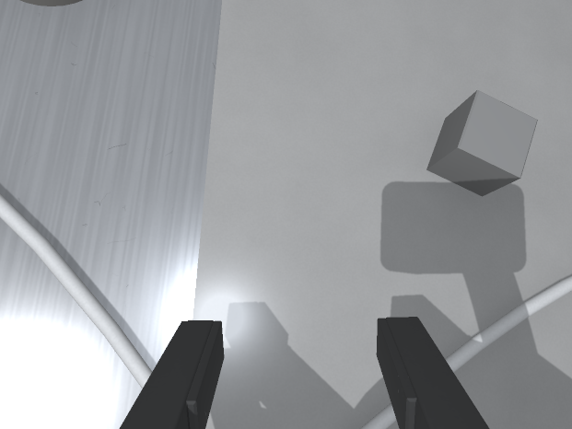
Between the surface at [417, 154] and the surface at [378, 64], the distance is 1.6 inches.
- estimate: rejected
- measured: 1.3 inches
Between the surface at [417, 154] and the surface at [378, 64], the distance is 1.3 inches.
